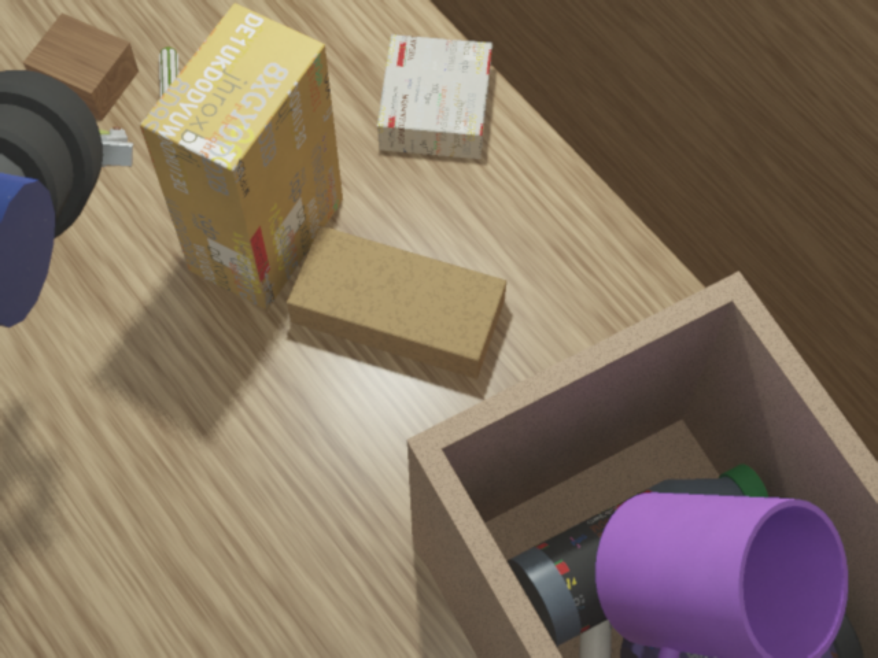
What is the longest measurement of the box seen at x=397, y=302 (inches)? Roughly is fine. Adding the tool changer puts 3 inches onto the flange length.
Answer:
5
